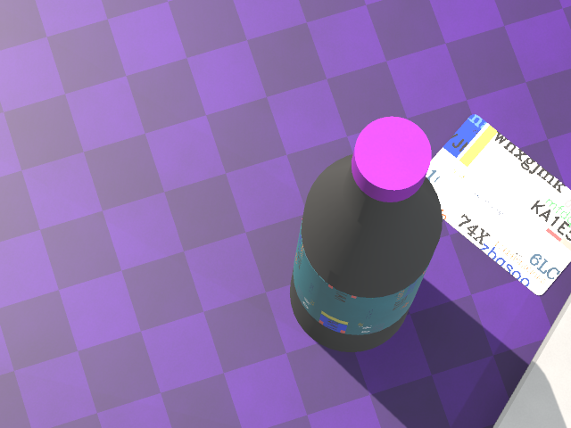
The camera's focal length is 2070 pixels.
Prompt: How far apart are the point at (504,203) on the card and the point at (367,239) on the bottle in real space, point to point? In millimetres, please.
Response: 199

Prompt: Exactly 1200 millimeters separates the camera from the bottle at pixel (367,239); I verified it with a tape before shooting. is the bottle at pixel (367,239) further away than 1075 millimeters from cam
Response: yes

